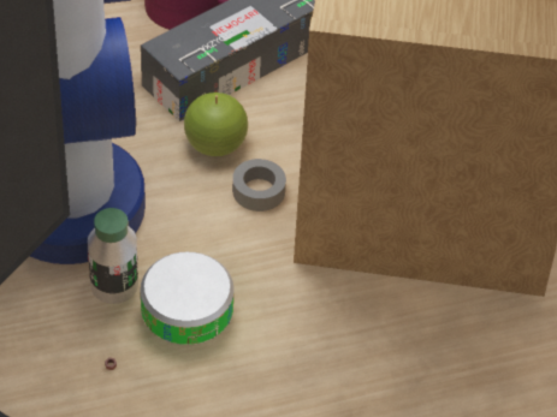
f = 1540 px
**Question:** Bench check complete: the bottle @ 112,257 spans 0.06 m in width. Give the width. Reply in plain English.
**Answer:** It's 0.06 m.

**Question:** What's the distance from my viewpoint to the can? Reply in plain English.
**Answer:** 1.92 m from the camera.

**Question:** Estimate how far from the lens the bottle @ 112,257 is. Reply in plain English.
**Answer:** The camera is 1.92 m from the bottle @ 112,257.

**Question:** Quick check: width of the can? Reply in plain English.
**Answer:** 0.11 m wide.

